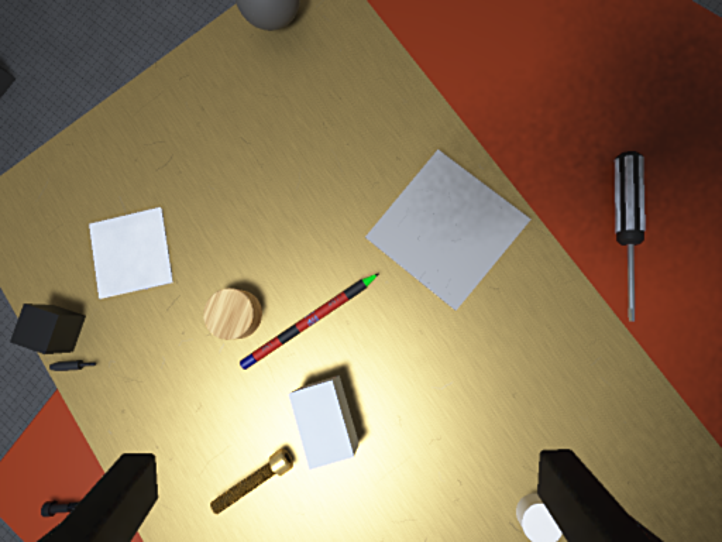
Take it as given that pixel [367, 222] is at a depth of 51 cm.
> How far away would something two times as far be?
102 cm
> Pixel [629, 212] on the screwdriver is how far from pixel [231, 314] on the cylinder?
Around 40.3 cm
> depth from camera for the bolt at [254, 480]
Around 47.5 cm
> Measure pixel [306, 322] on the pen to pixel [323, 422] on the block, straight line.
Around 10.3 cm
